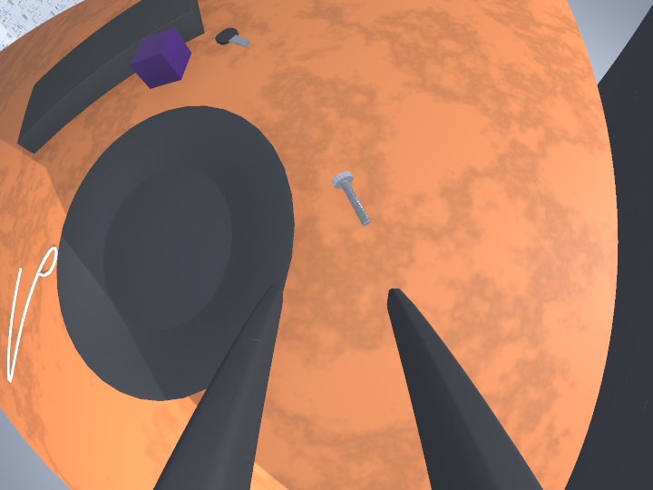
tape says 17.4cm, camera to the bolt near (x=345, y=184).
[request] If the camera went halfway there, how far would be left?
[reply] That would be 8.7cm.
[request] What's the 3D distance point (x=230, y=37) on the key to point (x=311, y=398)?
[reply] Straight-line distance, point (x=230, y=37) on the key to point (x=311, y=398): 29cm.
